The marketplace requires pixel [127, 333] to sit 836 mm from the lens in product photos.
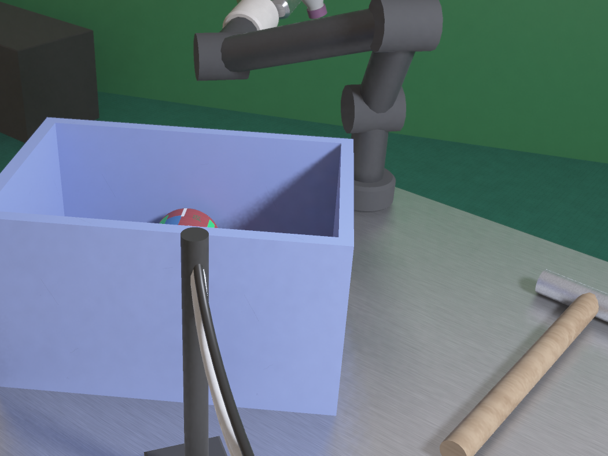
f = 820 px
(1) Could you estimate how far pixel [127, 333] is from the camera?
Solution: Around 675 mm.
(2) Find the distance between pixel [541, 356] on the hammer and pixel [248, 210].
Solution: Around 311 mm.
